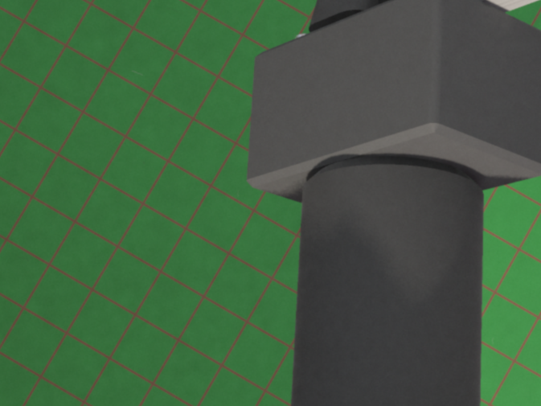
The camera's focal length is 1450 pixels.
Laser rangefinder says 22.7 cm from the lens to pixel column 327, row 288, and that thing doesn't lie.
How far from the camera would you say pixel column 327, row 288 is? 22.7 cm
